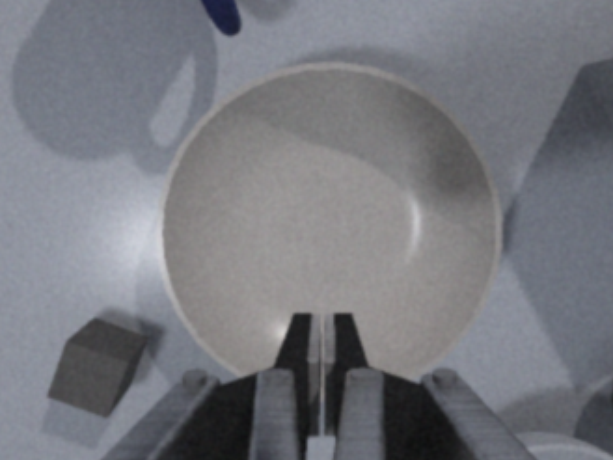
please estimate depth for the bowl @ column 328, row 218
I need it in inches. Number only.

10.5

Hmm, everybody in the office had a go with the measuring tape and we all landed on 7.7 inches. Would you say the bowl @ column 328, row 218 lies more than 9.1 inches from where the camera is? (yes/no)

no

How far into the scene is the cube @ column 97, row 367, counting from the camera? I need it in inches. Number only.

7.4

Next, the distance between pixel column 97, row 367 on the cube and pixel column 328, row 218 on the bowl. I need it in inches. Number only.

3.9

